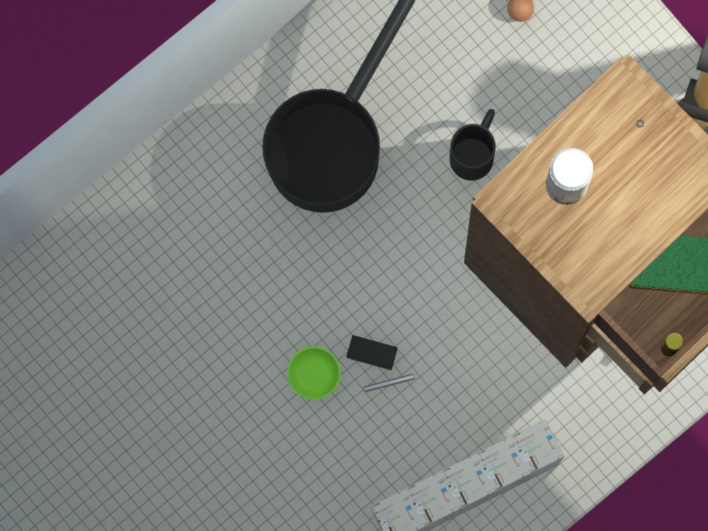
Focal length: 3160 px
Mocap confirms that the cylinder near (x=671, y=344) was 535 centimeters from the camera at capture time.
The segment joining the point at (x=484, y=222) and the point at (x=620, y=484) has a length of 88 centimeters.
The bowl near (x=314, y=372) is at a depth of 607 centimeters.
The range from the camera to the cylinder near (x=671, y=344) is 535 centimeters.
